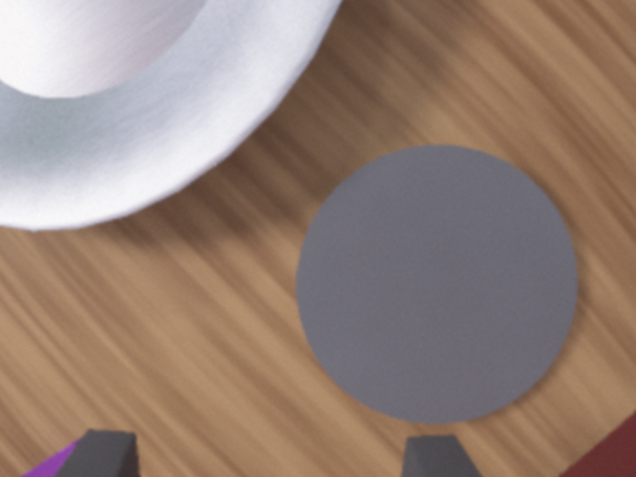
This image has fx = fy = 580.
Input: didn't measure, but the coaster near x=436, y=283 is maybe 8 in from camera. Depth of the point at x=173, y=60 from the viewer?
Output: Approximately 6.7 in
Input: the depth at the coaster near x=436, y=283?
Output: Approximately 6.7 in
